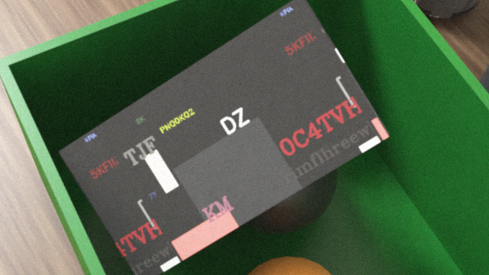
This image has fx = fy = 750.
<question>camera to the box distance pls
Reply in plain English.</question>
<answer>The camera is 32.6 cm from the box.</answer>
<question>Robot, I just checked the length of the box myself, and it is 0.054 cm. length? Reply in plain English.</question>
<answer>That 0.054 cm doesn't fit this picture. I'd estimate 12.7 cm.</answer>
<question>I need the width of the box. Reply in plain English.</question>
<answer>Approximately 7 cm.</answer>
